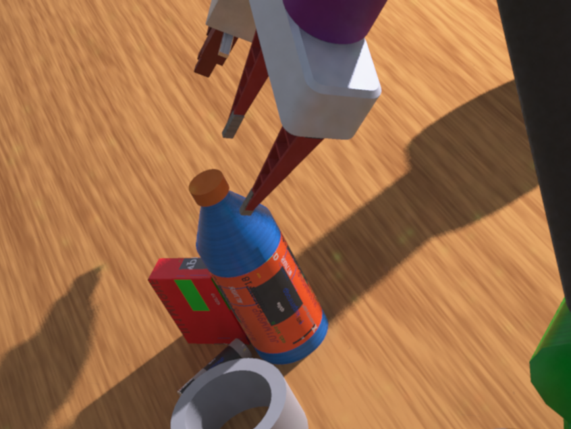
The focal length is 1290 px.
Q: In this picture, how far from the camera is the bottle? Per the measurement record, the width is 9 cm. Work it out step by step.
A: True size ≈ 9.0 cm (your figure)
Edge pixels: (217, 284), (288, 245)
Size in pixels = √((288 - 217)² + (284 - 245)²) = 81 px
Distance = focal length × true size / size in pixels = 1290 × 9.0 / 81 = 143.3 cm
